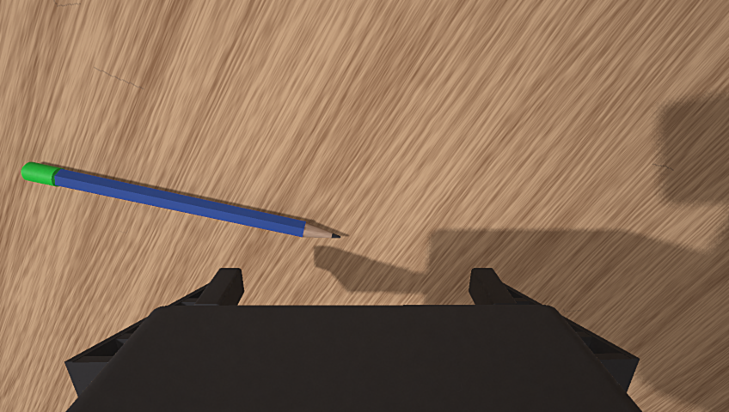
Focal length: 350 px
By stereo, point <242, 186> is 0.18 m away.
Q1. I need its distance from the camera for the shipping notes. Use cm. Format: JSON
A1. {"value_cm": 18}

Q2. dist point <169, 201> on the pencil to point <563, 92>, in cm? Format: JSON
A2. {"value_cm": 20}

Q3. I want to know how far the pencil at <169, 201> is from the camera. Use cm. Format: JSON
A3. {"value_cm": 17.3}

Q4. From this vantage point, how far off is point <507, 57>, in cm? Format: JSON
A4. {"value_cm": 15.9}

